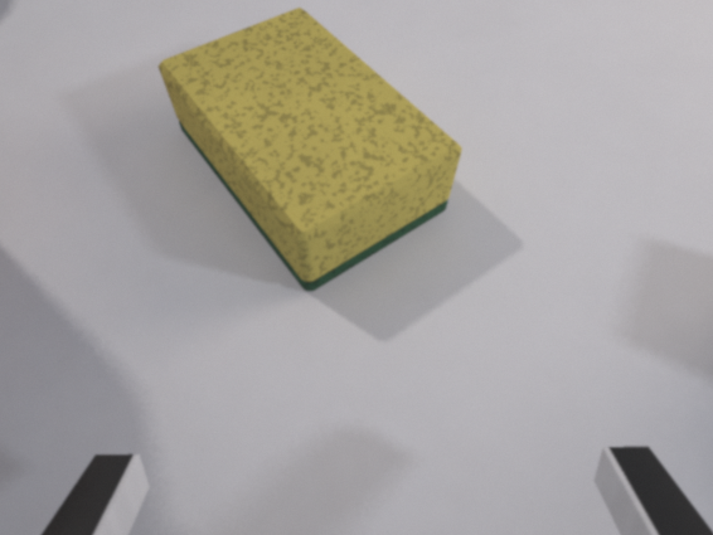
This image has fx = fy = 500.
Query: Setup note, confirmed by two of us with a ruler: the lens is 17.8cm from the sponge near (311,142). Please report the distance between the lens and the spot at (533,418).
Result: 16.5cm from the camera.
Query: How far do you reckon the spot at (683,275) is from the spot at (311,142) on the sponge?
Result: Straight line: 15.3cm.
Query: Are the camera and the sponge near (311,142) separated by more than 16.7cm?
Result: Yes
